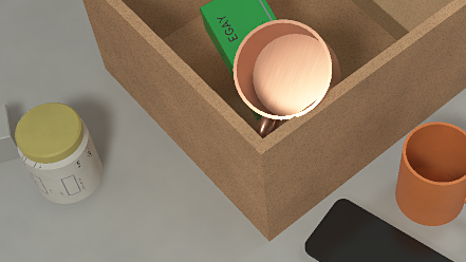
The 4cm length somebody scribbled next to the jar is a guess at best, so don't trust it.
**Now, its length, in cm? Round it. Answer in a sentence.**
The overall length of the jar works out to 11cm.

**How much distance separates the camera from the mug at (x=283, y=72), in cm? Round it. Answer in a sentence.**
The range from the camera to the mug at (x=283, y=72) is 82cm.

